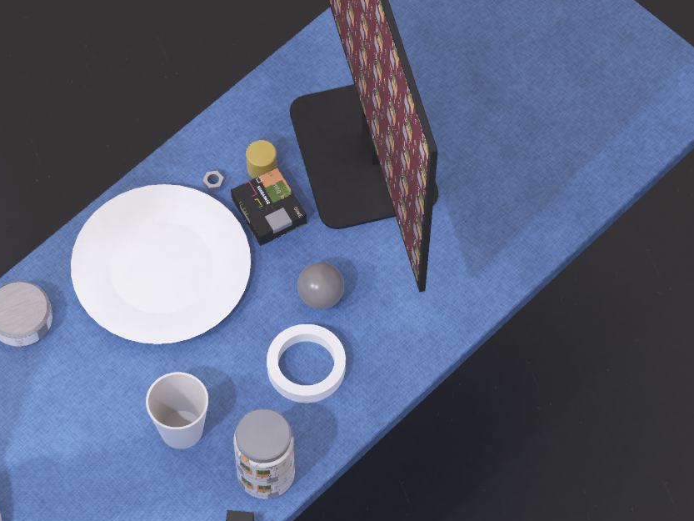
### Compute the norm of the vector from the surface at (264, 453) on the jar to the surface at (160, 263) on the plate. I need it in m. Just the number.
0.39

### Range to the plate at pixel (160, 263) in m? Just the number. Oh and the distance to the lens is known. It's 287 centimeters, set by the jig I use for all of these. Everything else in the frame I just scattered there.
2.87

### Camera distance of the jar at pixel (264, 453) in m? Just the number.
2.6

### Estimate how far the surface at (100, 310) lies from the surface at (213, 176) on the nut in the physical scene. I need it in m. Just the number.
0.26

